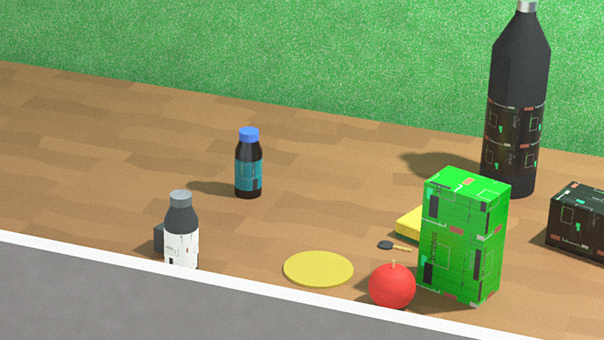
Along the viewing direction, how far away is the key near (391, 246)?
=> 1.86 m
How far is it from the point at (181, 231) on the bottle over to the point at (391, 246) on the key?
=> 0.32 m
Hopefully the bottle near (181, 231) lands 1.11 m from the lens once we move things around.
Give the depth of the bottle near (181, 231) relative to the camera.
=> 1.73 m
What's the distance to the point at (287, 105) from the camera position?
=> 2.36 m
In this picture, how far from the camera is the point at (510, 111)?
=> 1.95 m
